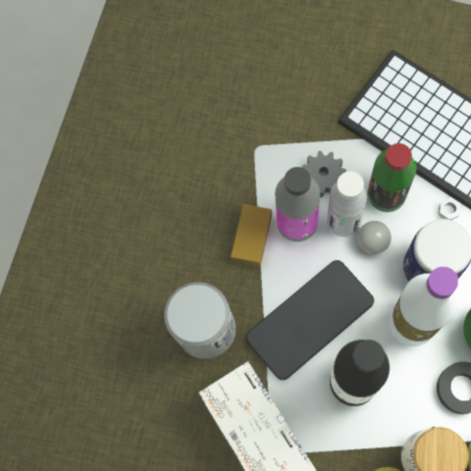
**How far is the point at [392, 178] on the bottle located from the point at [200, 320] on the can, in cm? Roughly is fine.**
28 centimetres.

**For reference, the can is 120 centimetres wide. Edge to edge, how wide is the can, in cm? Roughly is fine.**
I think there's been a mix-up: it looks like 7 centimetres, not 120 centimetres.

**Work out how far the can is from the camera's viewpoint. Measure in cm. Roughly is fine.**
95 centimetres.

